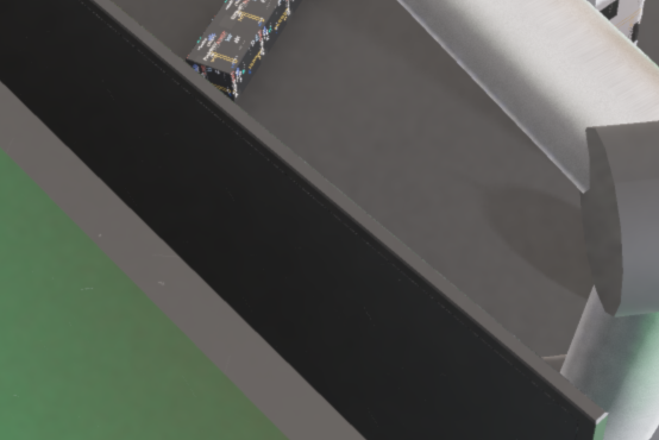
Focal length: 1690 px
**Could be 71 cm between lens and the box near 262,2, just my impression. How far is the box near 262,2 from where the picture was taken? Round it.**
147 cm.

